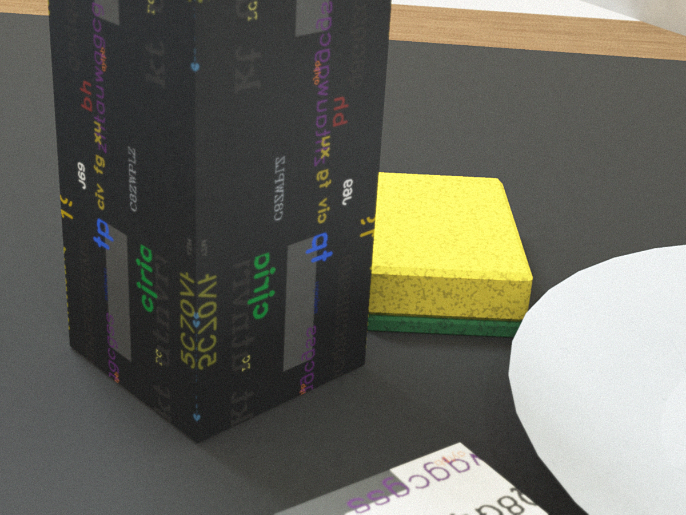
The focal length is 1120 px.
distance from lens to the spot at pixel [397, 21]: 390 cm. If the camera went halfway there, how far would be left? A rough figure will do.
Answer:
195 cm
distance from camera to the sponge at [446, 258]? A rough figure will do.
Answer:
34 cm
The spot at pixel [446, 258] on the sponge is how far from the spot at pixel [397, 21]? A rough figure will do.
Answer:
366 cm
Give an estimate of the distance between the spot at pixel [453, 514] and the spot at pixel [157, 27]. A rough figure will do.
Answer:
12 cm
